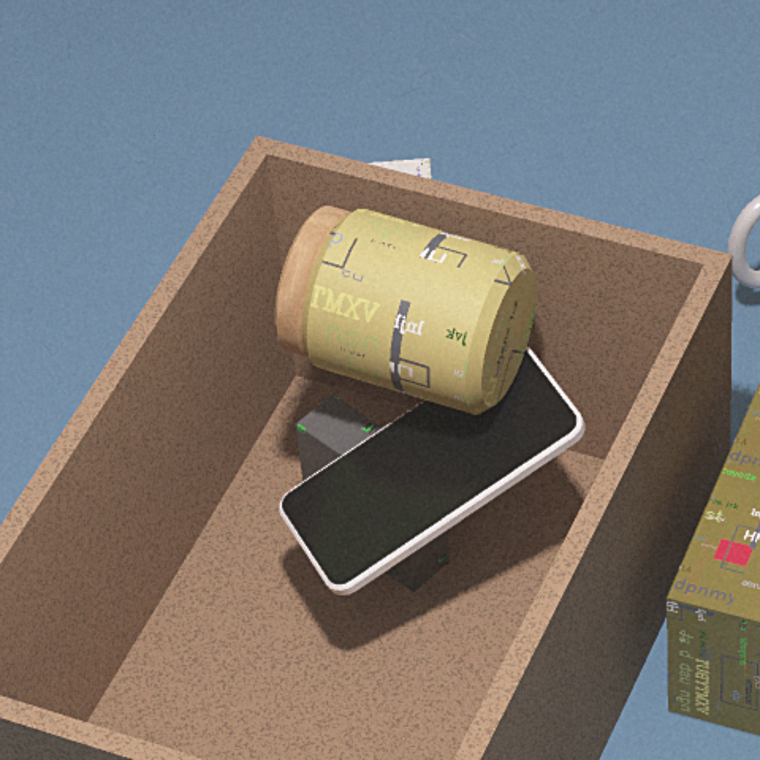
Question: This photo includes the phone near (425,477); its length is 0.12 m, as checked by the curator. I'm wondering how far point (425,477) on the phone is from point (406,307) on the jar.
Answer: 0.08 m

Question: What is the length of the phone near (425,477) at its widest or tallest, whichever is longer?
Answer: 0.12 m

